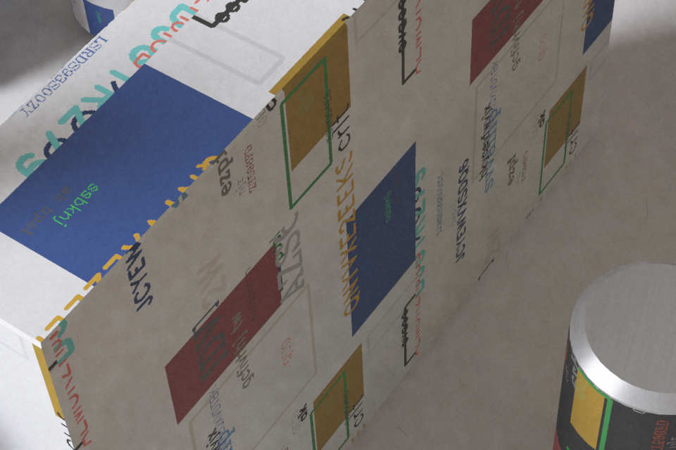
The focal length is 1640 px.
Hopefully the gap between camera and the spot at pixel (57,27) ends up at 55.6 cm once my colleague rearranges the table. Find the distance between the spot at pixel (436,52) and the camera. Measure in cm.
Along the camera's viewing axis, the spot at pixel (436,52) is 50.5 cm out.
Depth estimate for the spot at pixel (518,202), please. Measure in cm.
Relative to the camera, the spot at pixel (518,202) sits at a depth of 64.5 cm.
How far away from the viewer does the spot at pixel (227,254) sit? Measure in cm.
The distance from the camera to the spot at pixel (227,254) is 44.4 cm.
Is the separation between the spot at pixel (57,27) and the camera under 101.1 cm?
yes
